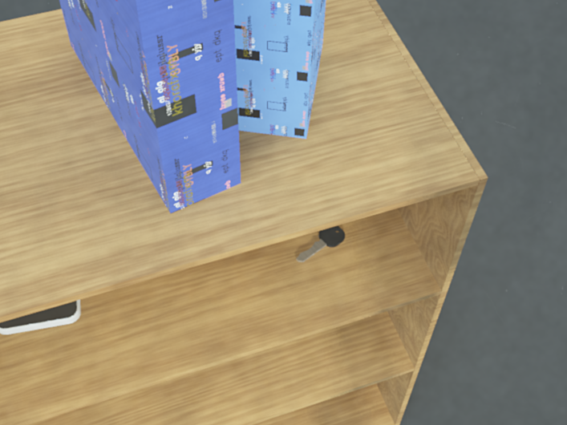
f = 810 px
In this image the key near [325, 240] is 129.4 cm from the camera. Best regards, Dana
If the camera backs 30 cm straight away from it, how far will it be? 159.4 cm
